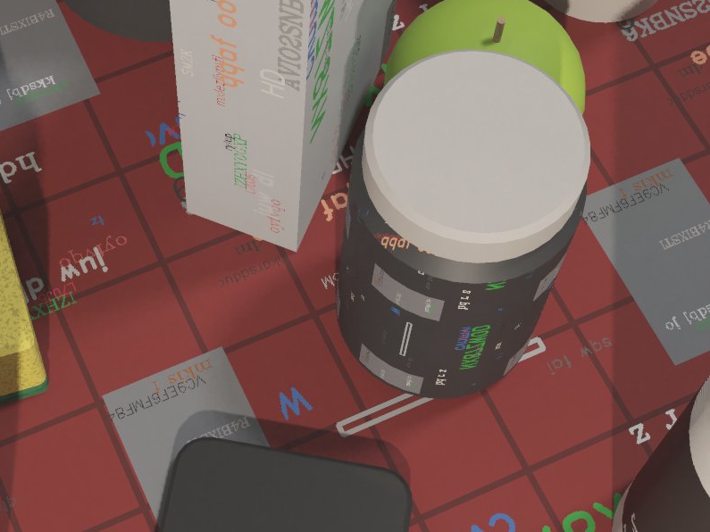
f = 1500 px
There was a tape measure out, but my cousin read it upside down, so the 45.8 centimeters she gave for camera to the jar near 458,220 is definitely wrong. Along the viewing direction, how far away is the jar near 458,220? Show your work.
Real size ≈ 6.2 cm
Edges: (350, 179), (560, 266)
Size in the image = sqrt((560 - 350)^2 + (266 - 179)^2) = 227 px
Distance = focal length * real size / size in the image = 1500 * 6.2 / 227 = 41.0 cm
